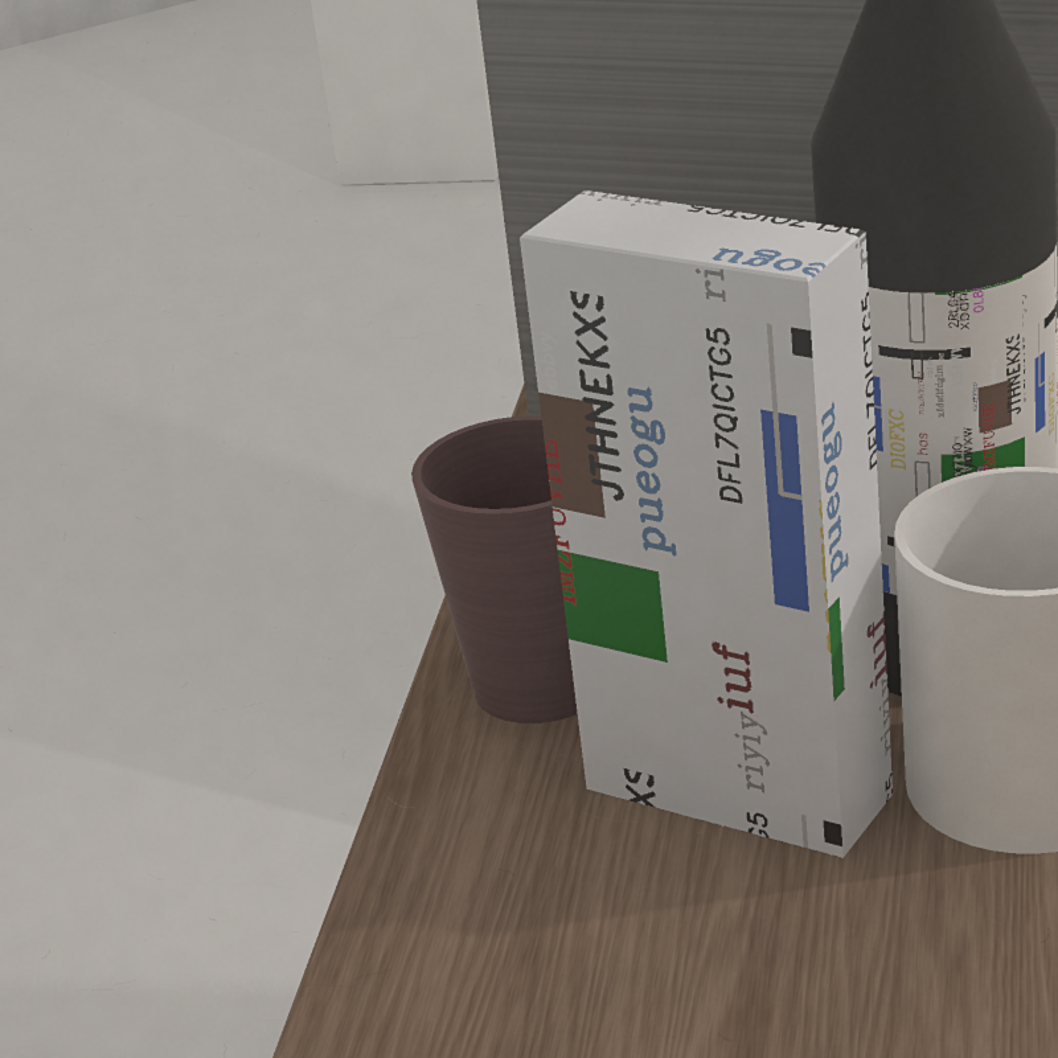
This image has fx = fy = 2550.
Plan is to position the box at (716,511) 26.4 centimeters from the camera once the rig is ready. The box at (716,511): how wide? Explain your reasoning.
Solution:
Depth ≈ 76.1 cm
Endpoints: (555, 532), (879, 516)
Size in the image = sqrt((879 - 555)^2 + (532 - 516)^2) = 324 px
Physical size = depth * size in the image / focal length = 76.1 * 324 / 2550 = 9.7 cm
